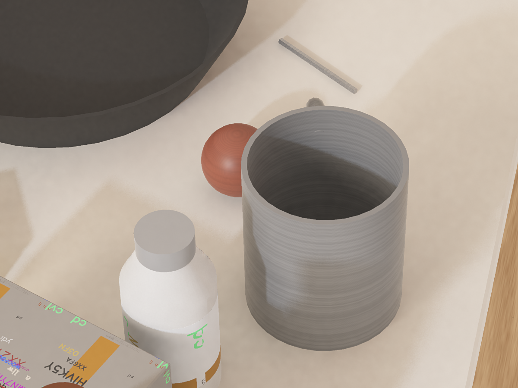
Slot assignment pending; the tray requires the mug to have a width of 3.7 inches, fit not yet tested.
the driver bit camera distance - 45.2 inches
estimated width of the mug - 3.4 inches
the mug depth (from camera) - 37 inches
